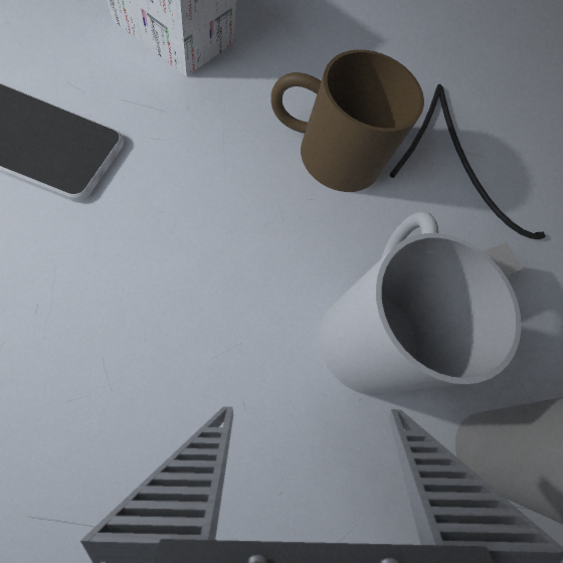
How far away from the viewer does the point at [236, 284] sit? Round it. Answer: 29 centimeters
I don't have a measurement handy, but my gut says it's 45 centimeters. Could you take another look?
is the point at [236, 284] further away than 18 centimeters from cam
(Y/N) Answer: Y
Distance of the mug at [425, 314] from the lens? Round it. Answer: 27 centimeters
